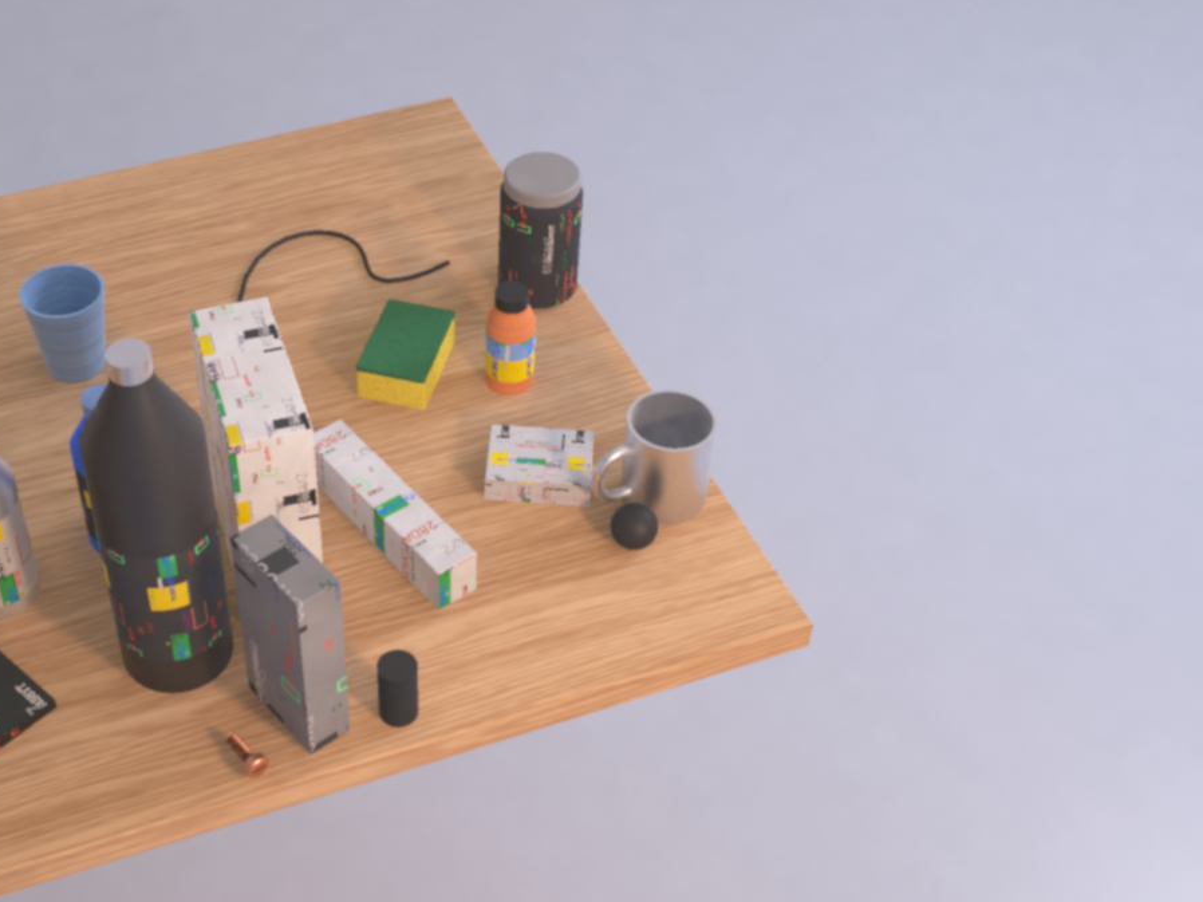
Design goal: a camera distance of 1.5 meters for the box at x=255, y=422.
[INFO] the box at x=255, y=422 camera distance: 1.3 meters.
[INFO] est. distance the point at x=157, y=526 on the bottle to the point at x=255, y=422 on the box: 0.1 meters.
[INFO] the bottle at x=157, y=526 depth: 1.2 meters.
